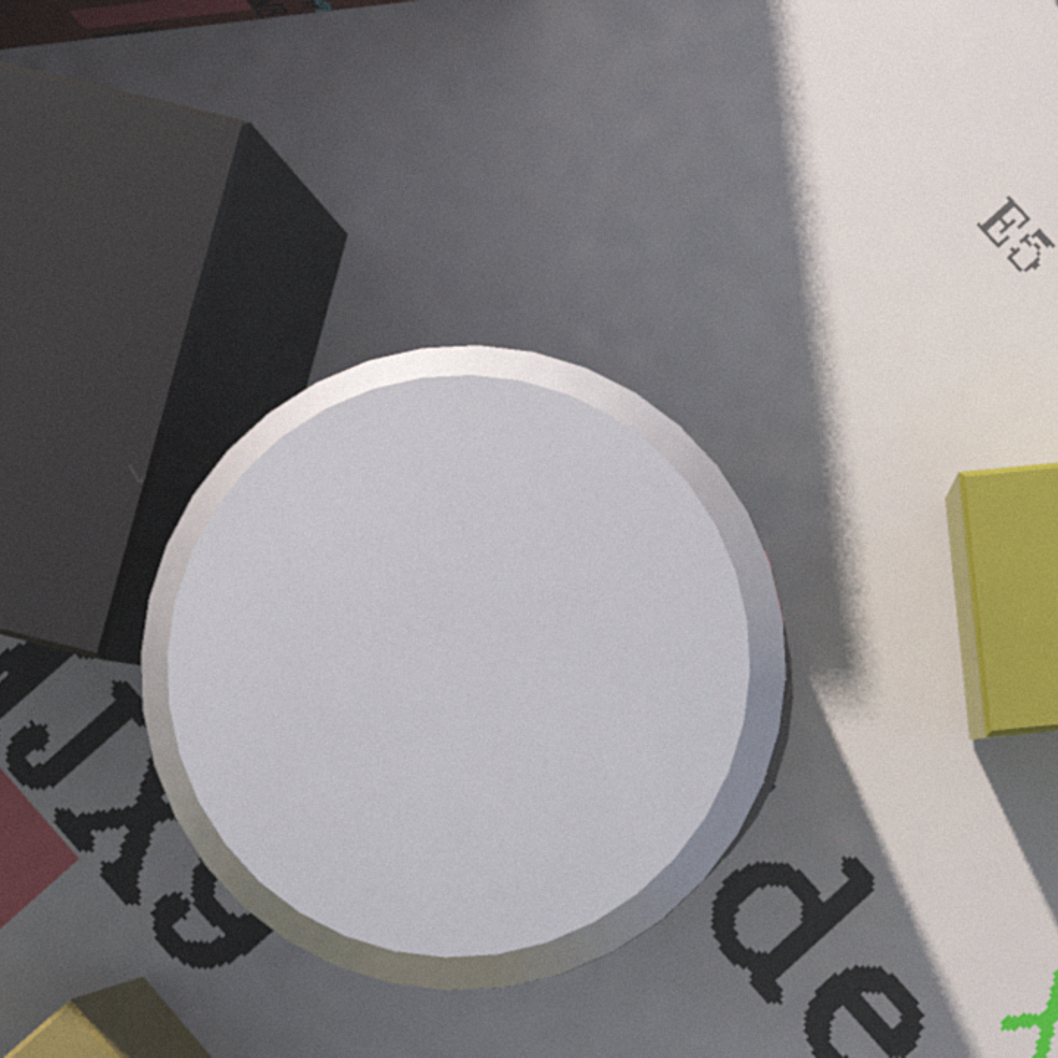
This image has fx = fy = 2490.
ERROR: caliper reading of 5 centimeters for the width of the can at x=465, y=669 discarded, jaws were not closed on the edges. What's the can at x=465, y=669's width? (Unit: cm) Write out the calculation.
Depth ≈ 28.4 cm
Edges: (227, 886), (702, 448)
Span in the image = sqrt((702 - 227)^2 + (886 - 448)^2) = 646 px
True span = depth * span in the image / focal length = 28.4 * 646 / 2490 = 7.4 cm
